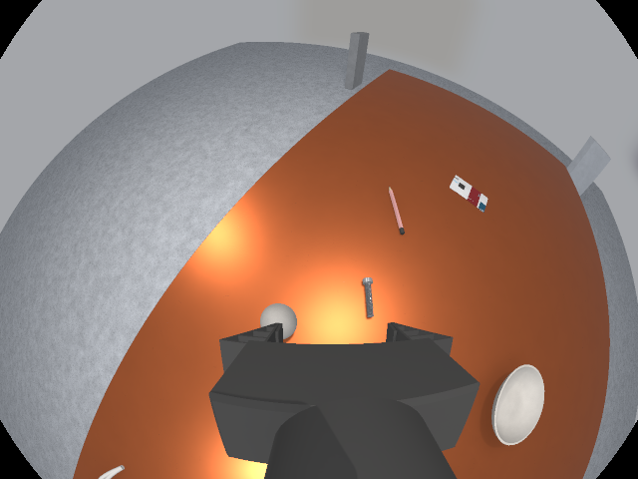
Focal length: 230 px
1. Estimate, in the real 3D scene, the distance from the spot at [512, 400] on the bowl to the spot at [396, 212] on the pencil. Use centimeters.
I get 34.8 cm.
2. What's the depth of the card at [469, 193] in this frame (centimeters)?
Maybe 37.8 cm.
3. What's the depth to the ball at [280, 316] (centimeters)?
Maybe 21.4 cm.
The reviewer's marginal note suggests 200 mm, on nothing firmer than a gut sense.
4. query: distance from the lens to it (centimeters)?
About 21.4 cm from the camera.
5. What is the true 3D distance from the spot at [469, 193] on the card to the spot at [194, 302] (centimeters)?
Looks like 50.2 cm.
